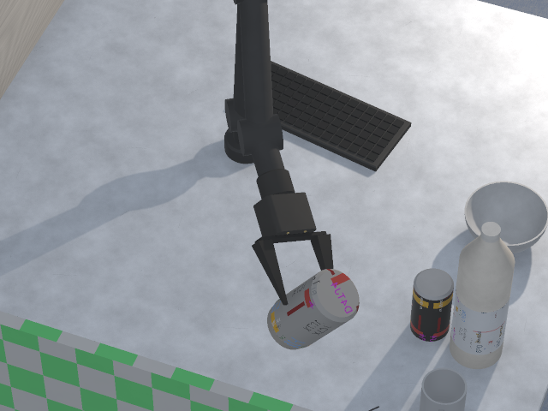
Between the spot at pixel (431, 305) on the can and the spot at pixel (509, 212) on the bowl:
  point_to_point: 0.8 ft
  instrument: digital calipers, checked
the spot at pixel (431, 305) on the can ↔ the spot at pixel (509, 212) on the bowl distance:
0.8 ft
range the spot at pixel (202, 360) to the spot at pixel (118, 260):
0.6 ft
